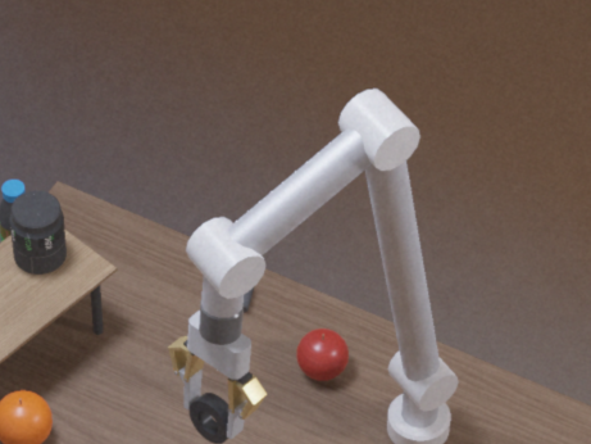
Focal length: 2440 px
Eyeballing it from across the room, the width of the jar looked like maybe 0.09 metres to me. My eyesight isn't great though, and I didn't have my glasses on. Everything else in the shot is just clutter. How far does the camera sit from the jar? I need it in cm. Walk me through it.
Real size: about 6.8 cm
Edges: (12, 234), (64, 230)
Apparent size = sqrt((64 - 12)^2 + (234 - 230)^2) = 52 px
Depth = focal length * real size / apparent size = 2440 * 6.8 / 52 = 319.1 cm
